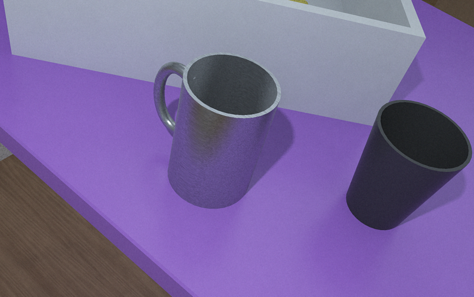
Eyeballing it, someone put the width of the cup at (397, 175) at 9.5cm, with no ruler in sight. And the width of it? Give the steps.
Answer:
Distance from the camera ≈ 39.2 cm
Edges: (371, 130), (429, 197)
Size in pixels = √((429 - 371)² + (197 - 130)²) = 89 px
Focal length ≈ 480 px
Real size = distance from the camera × size in pixels / focal length = 39.2 × 89 / 480 = 7.3 cm
